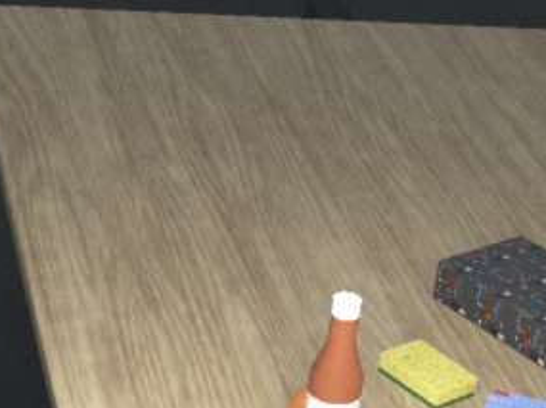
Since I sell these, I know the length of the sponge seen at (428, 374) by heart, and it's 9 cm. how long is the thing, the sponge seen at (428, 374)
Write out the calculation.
Physical span = 9.0 cm (from the question)
No estimate is needed, so the answer is 9.0 cm.
